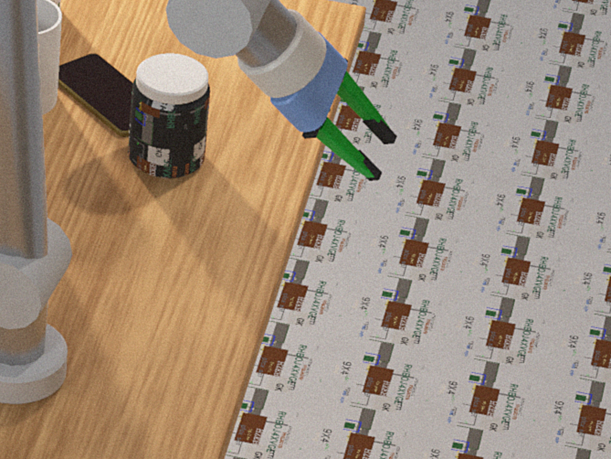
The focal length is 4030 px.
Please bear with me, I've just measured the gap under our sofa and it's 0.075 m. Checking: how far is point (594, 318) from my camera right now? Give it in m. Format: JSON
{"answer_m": 5.75}

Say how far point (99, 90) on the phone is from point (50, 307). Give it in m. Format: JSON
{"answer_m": 0.38}

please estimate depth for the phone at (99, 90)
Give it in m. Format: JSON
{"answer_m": 4.5}

